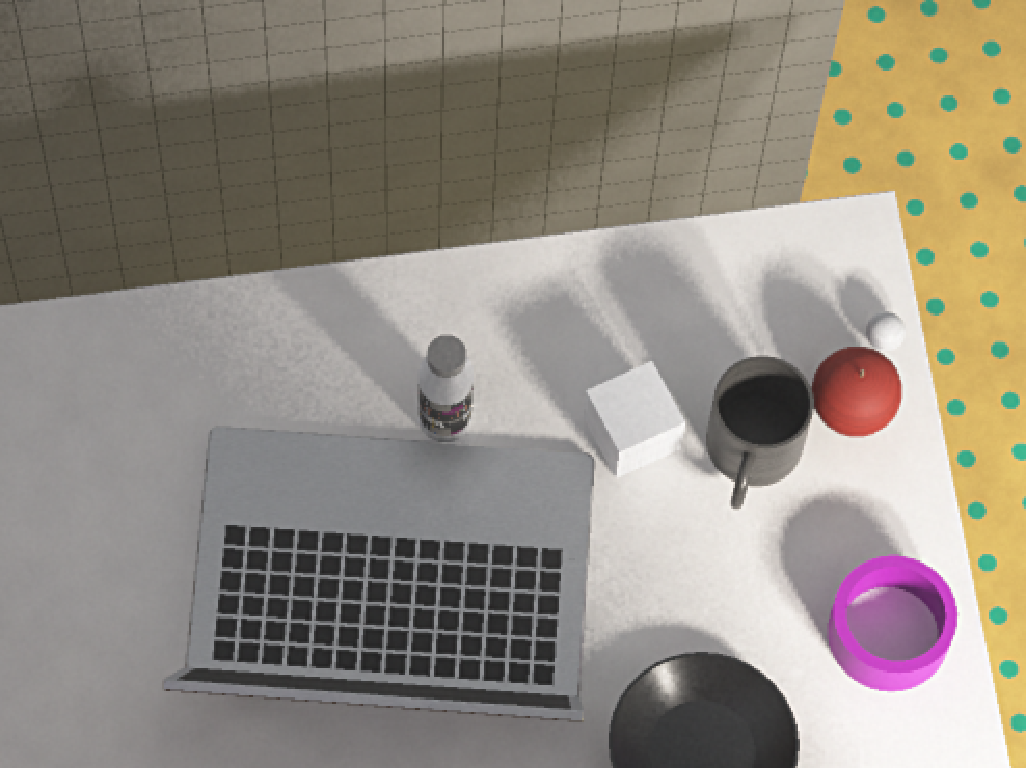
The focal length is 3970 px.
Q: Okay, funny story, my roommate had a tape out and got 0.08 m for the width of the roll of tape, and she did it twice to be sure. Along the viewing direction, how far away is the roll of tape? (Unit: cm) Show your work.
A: Actual span ≈ 8.0 cm (as stated)
Edge pixels: (836, 600), (947, 646)
Span in pixels = sqrt((947 - 836)^2 + (646 - 600)^2) = 120 px
Depth = focal length * actual span / span in pixels = 3970 * 8.0 / 120 = 264.7 cm
